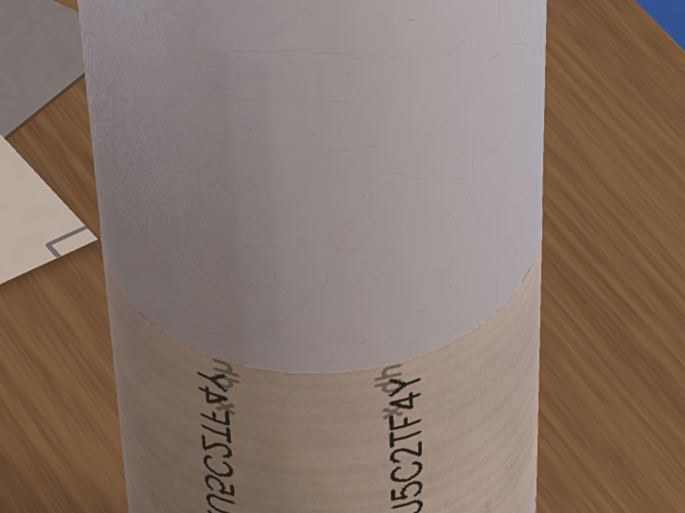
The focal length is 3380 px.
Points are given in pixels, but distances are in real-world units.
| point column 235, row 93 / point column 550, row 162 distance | 329 mm |
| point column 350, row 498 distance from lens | 666 mm |
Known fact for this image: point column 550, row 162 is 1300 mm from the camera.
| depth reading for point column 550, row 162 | 1300 mm |
